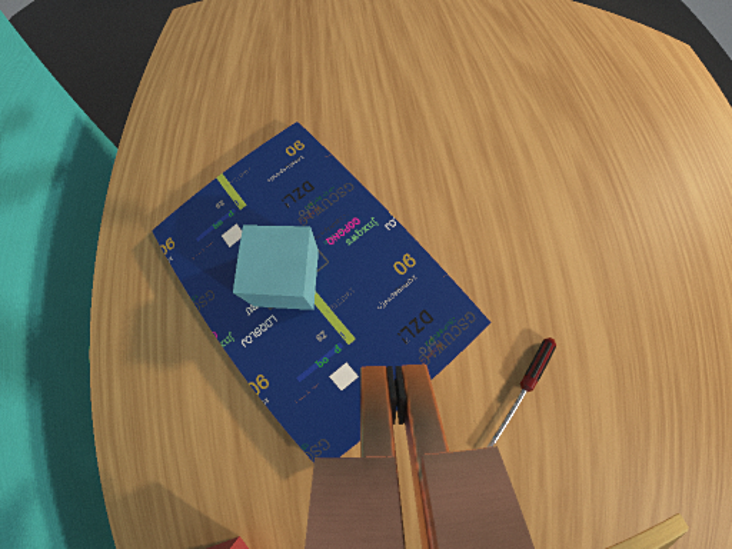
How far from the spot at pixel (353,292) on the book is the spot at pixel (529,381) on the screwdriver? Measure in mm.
144 millimetres.
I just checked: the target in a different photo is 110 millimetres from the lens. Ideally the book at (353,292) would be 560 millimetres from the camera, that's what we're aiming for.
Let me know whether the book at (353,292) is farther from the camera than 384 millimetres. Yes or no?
No.
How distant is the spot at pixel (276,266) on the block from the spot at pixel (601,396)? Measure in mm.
272 millimetres.
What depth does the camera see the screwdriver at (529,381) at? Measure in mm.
227 millimetres.
